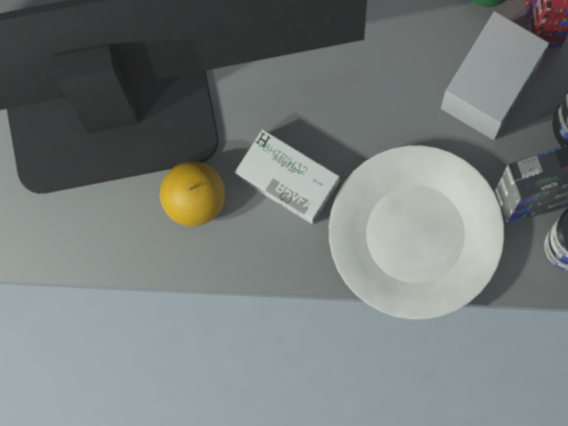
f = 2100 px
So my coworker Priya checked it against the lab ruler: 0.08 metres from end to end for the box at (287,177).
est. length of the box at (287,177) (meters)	0.08
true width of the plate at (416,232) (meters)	0.15
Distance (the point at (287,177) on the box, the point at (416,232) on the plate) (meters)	0.12
